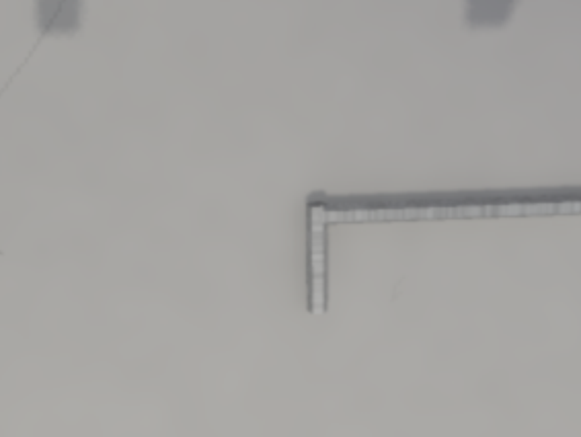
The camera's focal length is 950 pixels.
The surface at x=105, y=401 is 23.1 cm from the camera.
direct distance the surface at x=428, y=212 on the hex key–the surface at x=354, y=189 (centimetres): 1.7
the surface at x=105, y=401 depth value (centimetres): 23.1
